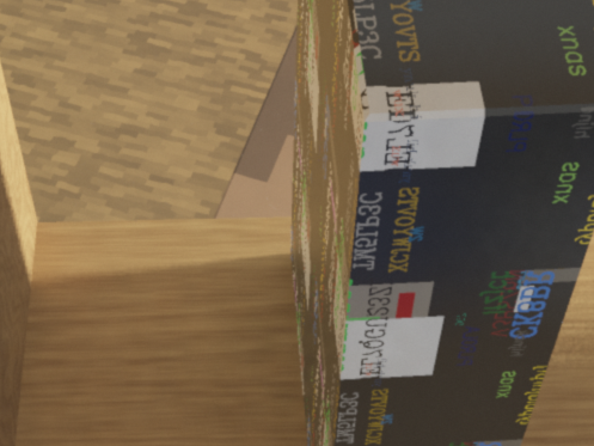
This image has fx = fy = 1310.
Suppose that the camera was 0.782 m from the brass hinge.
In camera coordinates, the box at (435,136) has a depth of 0.186 m.
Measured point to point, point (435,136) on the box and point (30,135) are 1.908 m apart.
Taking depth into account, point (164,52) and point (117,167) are 0.252 m apart.
